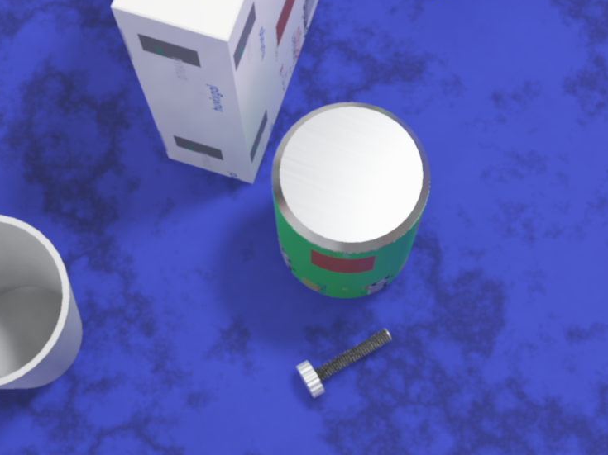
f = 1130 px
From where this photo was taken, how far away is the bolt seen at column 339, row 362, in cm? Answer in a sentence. Its depth is about 59.7 cm.
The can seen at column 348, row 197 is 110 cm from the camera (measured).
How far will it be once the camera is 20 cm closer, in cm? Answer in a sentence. It works out to 90 cm.
